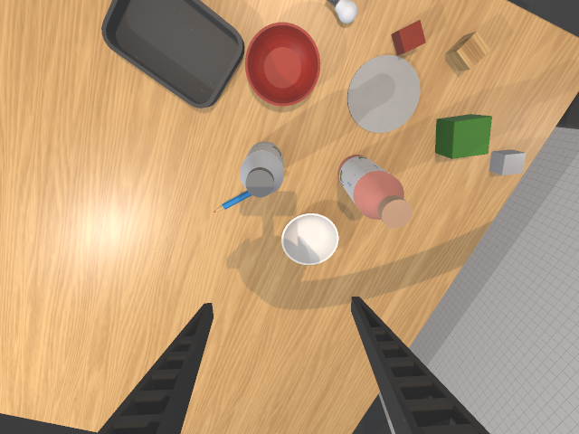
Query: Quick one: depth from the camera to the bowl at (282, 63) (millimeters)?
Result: I'd estimate 395 mm.
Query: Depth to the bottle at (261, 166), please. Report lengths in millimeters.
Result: Roughly 331 mm from the viewpoint.
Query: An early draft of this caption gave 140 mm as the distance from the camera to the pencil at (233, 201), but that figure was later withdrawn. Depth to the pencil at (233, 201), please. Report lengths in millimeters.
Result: The pencil at (233, 201) sits about 457 mm away.
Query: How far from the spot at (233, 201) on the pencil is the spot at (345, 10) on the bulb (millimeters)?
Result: roughly 284 mm
